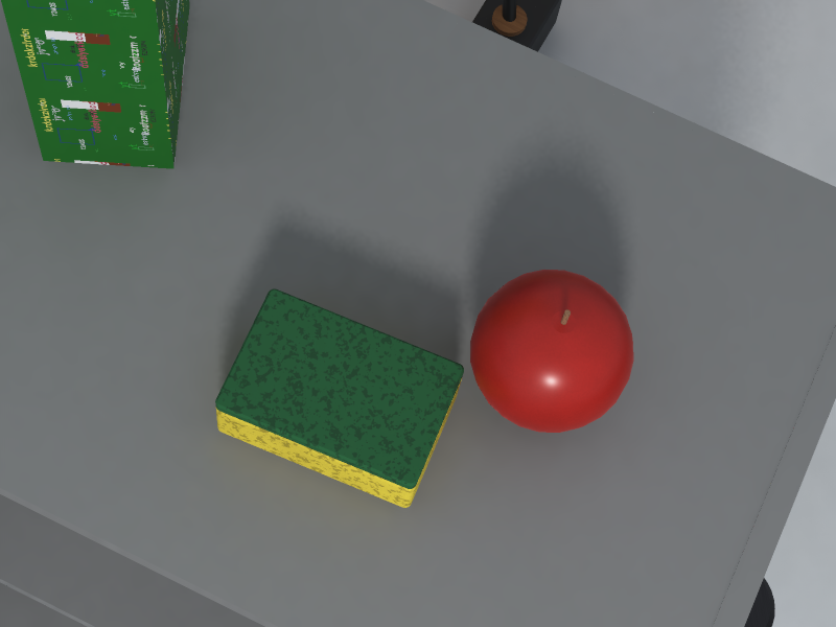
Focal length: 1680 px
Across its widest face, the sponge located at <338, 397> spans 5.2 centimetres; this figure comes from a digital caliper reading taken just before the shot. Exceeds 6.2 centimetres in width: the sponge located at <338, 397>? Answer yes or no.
no
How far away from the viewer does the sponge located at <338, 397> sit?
56.1 centimetres.
